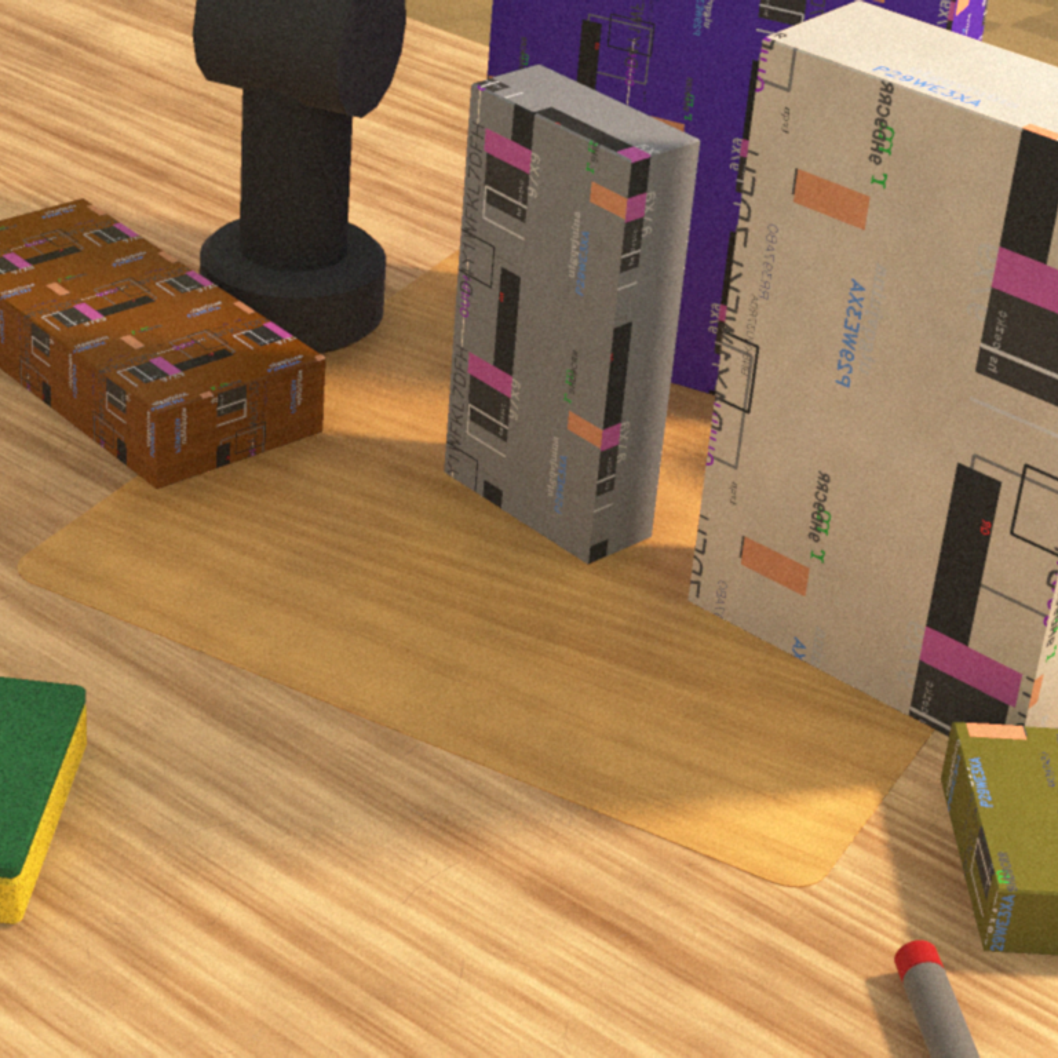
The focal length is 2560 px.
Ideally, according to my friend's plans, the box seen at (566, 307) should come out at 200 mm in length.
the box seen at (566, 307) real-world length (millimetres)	179
